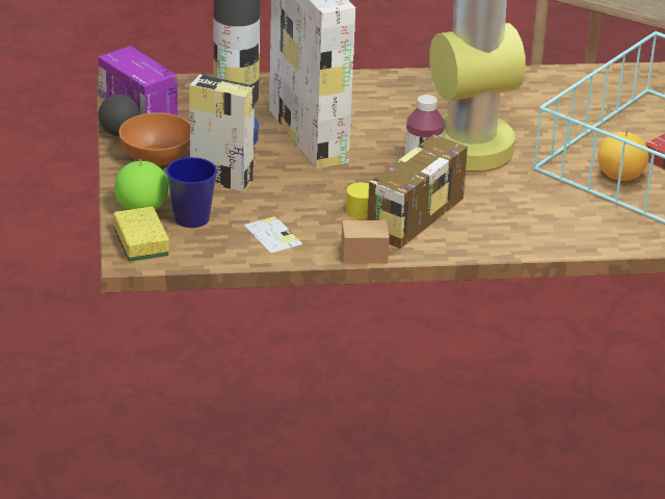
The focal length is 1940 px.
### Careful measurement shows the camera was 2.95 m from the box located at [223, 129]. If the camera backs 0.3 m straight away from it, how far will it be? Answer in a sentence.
That comes to 3.25 m.

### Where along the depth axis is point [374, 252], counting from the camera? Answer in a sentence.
In camera coordinates, point [374, 252] has a depth of 2.83 m.

